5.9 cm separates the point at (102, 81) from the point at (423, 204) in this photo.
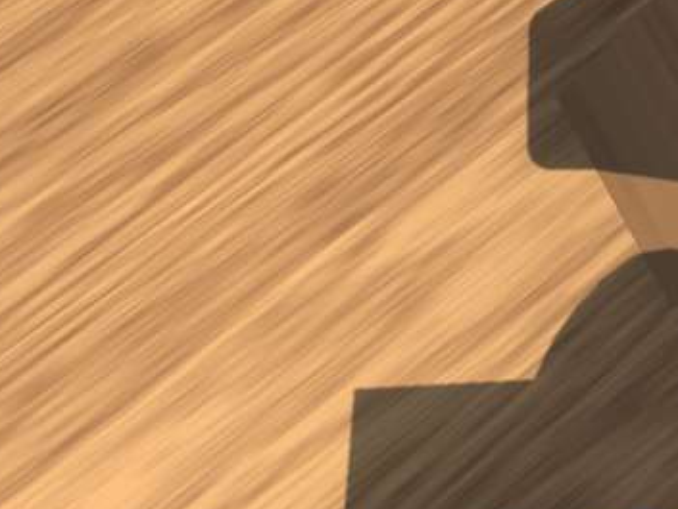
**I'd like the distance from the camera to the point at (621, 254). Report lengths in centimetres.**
14.6

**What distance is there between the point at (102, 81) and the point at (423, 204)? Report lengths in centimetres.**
5.9

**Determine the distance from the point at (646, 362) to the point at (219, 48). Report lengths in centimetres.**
9.1

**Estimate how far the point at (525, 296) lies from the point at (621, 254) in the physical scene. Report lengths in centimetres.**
1.9

